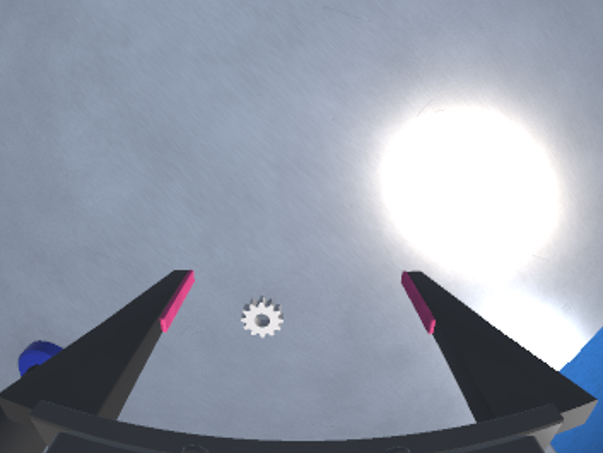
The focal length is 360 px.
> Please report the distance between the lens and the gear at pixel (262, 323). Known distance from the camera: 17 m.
17 m can't be right. It looks like about 0.27 m.
